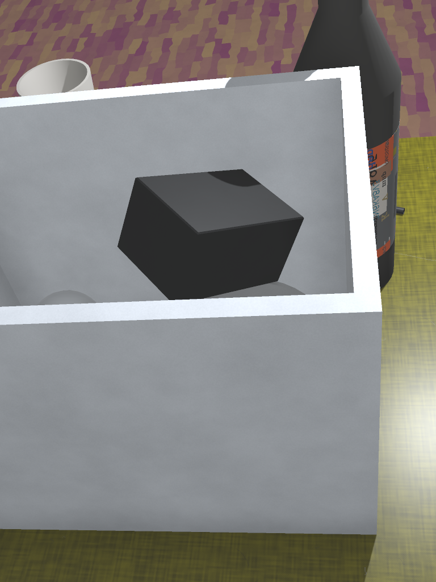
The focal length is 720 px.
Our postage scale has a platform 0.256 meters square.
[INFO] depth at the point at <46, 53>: 2.824 meters.
